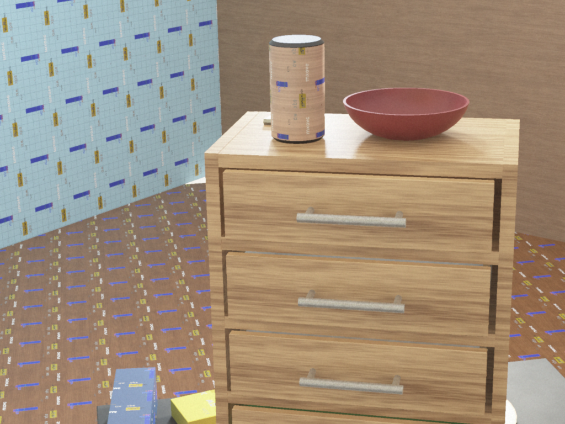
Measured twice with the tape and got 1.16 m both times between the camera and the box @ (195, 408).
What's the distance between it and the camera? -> 1.16 m
